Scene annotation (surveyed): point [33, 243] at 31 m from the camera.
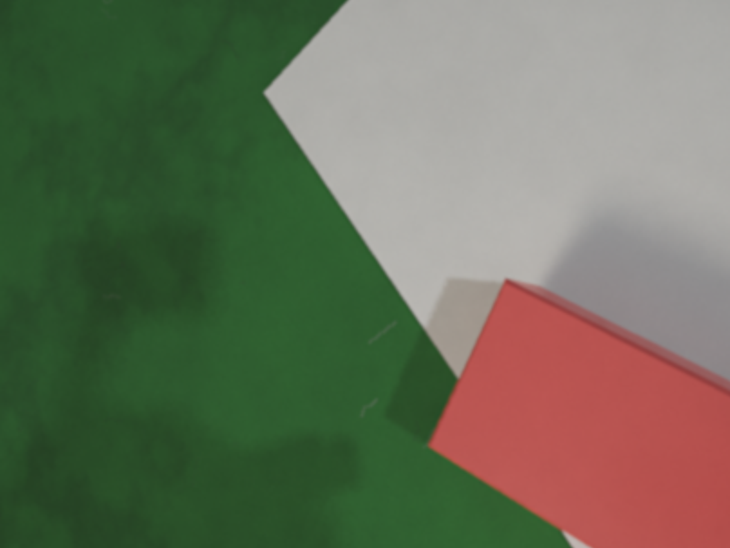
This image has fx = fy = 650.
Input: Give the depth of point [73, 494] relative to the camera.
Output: 29 centimetres
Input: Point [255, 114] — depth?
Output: 25.4 centimetres
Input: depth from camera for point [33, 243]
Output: Roughly 31.4 centimetres. The 31 m figure must have the wrong number or unit.
